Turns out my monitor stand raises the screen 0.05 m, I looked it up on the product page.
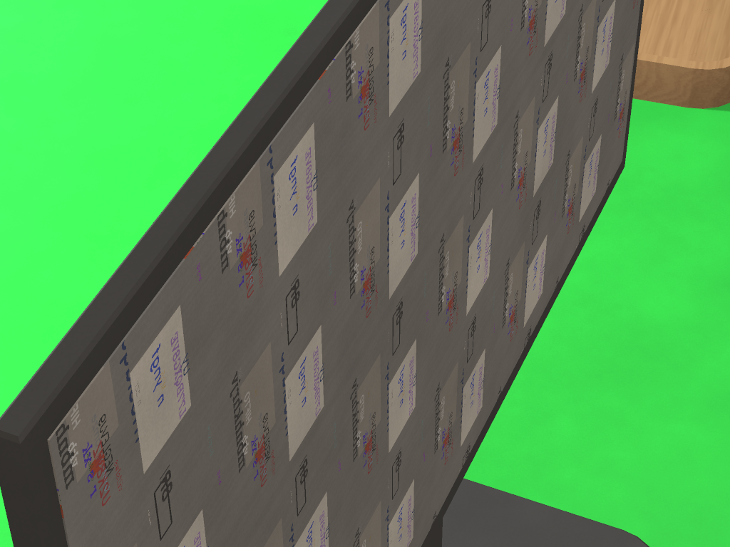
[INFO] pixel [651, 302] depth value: 1.03 m.
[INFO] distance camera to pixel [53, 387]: 0.39 m.
